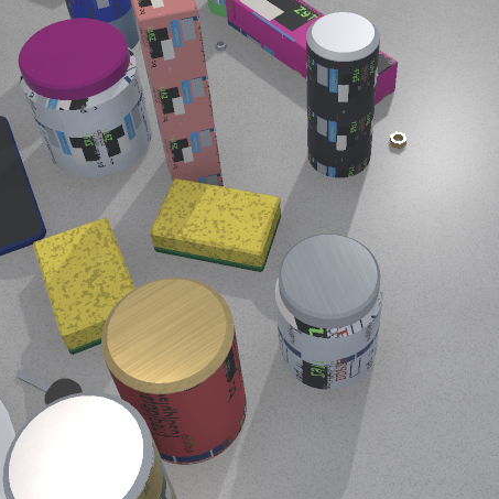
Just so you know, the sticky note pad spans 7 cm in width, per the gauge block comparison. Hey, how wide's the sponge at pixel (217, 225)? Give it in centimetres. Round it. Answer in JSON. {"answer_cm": 6}
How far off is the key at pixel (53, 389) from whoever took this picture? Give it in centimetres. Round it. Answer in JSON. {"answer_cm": 53}
